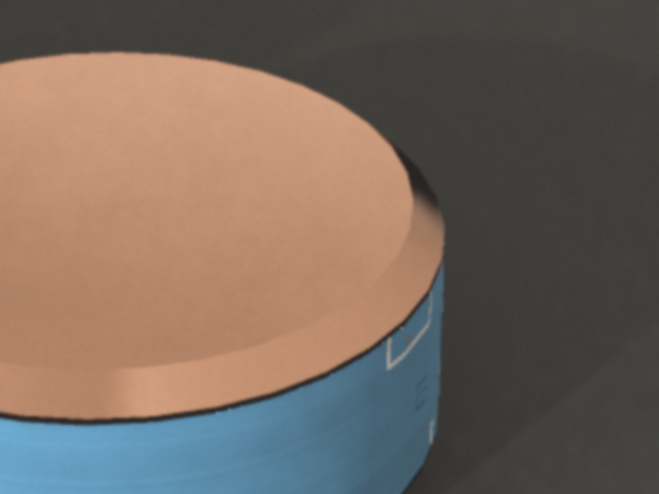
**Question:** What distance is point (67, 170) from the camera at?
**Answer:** 40.2 centimetres

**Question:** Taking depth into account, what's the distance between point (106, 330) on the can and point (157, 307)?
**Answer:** 0.8 centimetres

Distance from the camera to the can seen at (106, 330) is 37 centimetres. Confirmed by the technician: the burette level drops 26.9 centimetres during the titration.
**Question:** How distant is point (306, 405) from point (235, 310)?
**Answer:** 1.4 centimetres

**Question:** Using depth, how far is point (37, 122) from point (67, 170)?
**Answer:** 1.3 centimetres

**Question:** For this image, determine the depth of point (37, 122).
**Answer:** 41.2 centimetres

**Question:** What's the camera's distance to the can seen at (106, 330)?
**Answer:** 37 centimetres

